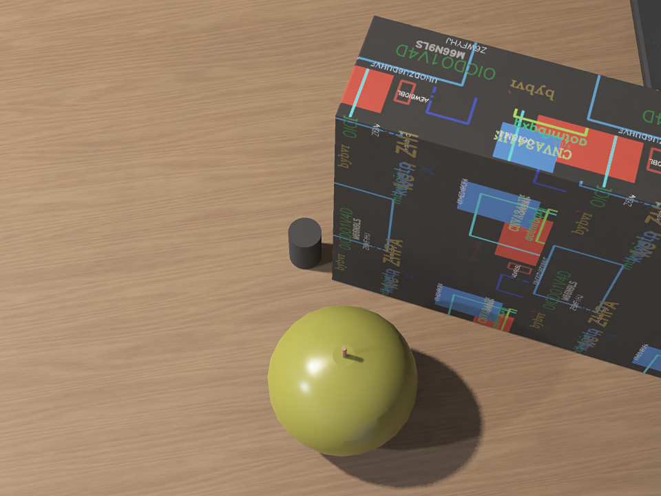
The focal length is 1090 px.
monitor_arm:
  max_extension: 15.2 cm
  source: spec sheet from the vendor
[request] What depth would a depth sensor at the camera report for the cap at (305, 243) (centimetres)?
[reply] About 60.7 cm.
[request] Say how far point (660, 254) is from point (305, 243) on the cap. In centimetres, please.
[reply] About 20.1 cm.
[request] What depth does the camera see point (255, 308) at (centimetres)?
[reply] About 62 cm.
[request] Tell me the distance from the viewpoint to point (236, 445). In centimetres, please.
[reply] About 58.5 cm.
